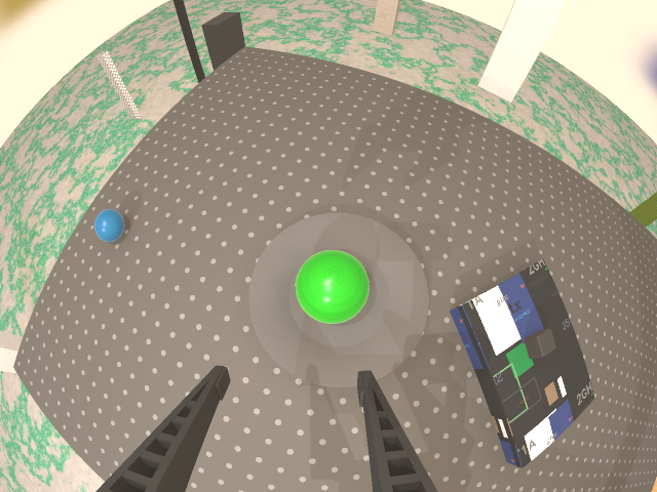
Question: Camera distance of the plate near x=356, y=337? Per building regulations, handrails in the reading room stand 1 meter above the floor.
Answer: 0.271 meters.

